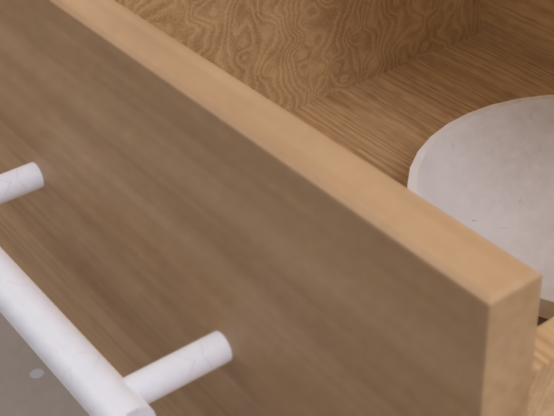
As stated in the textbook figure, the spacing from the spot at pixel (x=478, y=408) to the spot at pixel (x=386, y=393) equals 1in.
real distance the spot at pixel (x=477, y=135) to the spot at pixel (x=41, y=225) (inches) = 6.1
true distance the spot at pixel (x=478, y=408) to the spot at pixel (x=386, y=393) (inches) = 1
